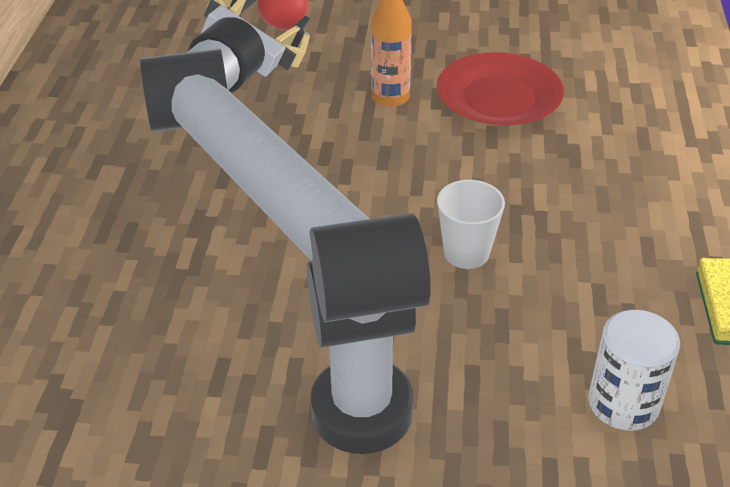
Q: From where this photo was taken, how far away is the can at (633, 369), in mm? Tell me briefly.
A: The distance between the lens and the can at (633, 369) is 966 mm.
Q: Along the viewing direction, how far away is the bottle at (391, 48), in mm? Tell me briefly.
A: The distance between the lens and the bottle at (391, 48) is 1381 mm.
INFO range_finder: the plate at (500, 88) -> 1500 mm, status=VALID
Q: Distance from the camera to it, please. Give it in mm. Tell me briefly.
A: Along the camera's viewing axis, the plate at (500, 88) is 1500 mm out.
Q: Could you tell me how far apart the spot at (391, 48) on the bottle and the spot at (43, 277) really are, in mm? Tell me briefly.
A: The spot at (391, 48) on the bottle and the spot at (43, 277) are 562 mm apart.
